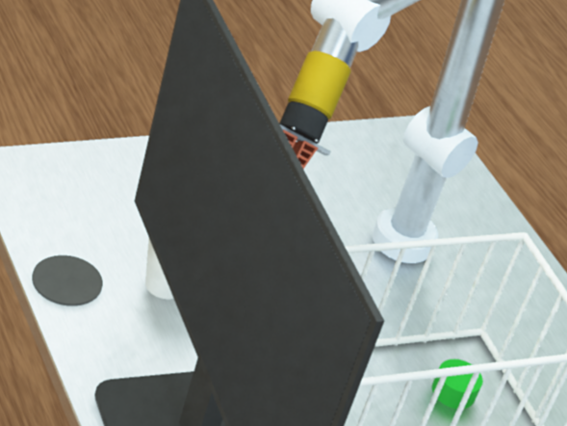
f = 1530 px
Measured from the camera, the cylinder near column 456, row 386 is 2.01 metres away.
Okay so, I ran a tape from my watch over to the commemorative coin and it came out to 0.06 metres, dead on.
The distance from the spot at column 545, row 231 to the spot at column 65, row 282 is 2 metres.
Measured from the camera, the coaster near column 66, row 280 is 2.02 metres away.
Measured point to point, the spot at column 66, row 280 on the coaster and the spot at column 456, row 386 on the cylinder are 0.53 metres apart.
